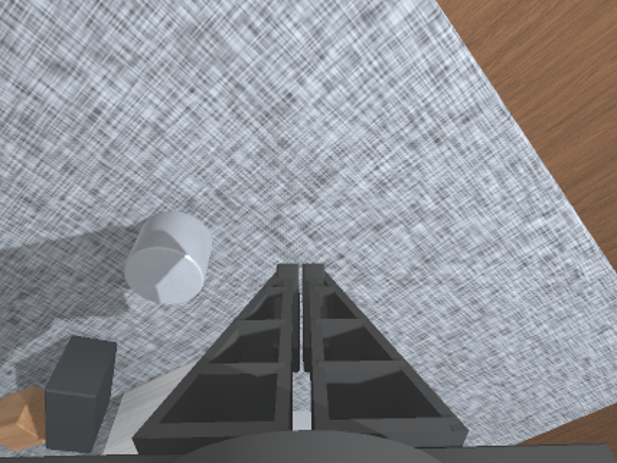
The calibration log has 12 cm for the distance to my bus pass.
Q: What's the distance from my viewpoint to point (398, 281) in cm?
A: 24.5 cm
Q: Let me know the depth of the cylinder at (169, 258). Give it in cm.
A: 18.9 cm
